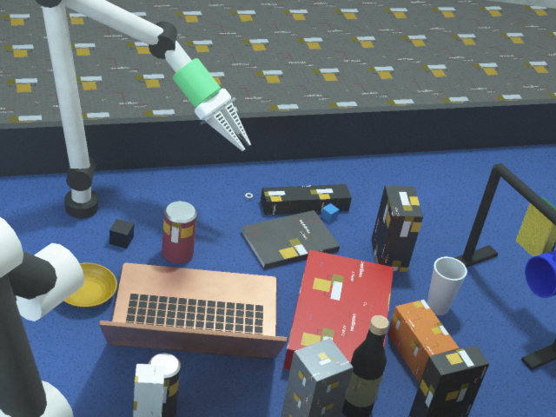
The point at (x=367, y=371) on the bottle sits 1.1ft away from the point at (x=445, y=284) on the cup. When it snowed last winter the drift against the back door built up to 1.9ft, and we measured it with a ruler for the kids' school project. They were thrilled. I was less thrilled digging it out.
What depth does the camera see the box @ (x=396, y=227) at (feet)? roughly 6.5ft
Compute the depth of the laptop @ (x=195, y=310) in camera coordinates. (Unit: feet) roughly 6.2ft
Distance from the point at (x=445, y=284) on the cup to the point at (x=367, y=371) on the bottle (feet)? 1.1ft
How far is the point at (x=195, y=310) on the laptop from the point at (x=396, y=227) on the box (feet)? roughly 1.5ft
